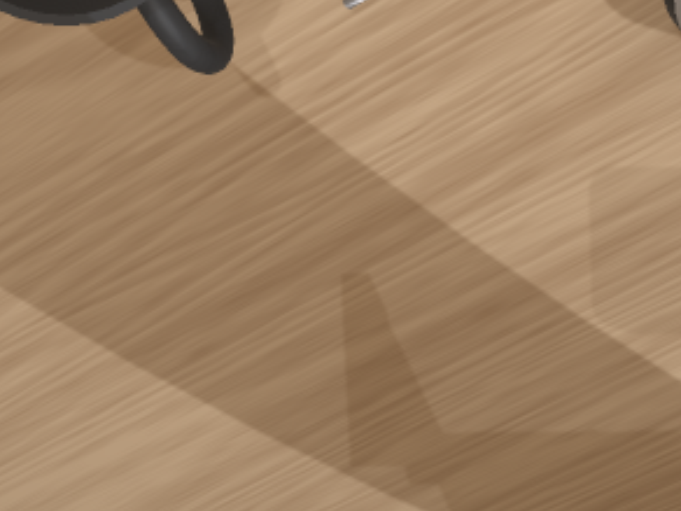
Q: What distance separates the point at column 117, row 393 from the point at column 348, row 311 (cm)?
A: 10.9 cm
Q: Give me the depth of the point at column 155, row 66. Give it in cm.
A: 36.8 cm
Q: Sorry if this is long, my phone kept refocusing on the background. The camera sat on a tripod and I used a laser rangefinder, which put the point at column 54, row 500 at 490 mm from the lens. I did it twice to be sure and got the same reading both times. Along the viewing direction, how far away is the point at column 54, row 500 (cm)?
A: 49 cm
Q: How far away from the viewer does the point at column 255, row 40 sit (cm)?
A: 36.5 cm
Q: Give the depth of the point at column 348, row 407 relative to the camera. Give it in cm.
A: 46.1 cm
